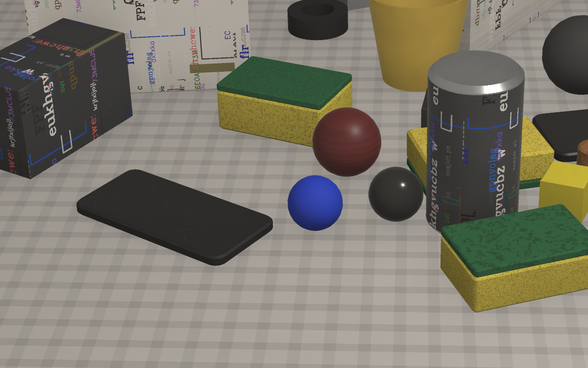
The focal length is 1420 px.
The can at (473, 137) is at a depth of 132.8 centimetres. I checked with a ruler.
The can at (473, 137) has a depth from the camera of 132.8 centimetres.
